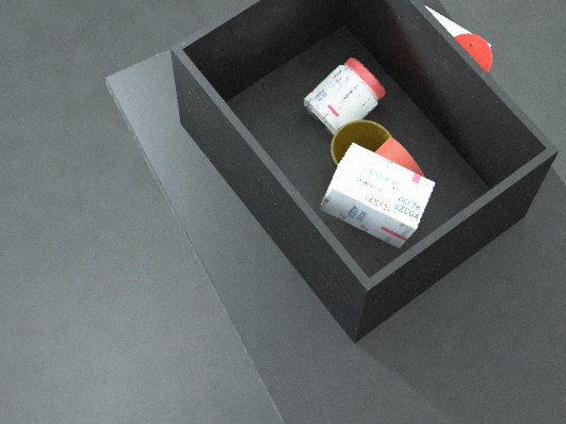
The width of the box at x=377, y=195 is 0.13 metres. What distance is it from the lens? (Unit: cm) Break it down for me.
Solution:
True size = 13.0 cm, as given
Edge pixels: (333, 174), (421, 217)
Size in the image = √((421 - 333)² + (217 - 174)²) = 98 px
Focal length ≈ 1210 px
Distance from the camera = focal length · true size / size in the image = 1210 · 13.0 / 98 = 160.5 cm
